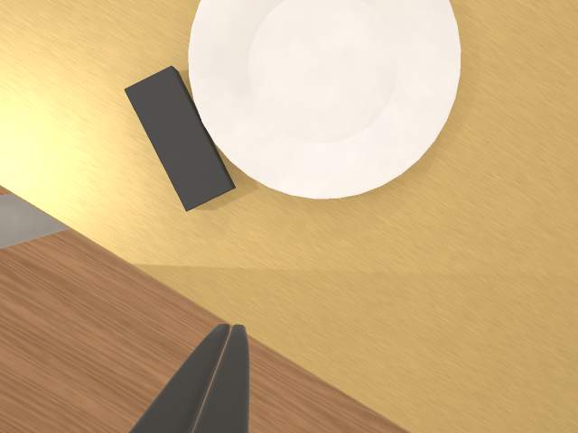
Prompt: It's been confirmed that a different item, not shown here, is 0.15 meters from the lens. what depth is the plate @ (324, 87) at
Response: 0.402 meters

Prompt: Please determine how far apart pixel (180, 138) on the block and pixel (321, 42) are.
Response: 0.143 meters

